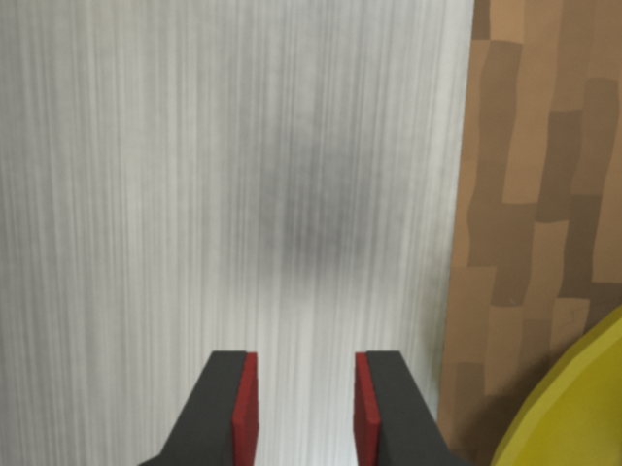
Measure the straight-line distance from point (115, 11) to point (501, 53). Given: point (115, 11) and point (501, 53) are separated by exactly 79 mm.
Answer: 79 mm
